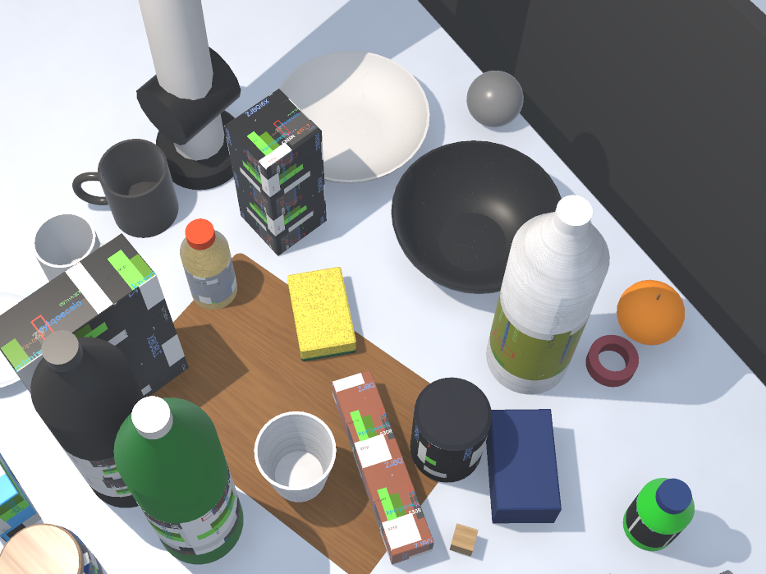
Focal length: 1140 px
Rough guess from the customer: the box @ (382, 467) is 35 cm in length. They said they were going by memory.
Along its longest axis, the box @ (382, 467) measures 19.3 cm.
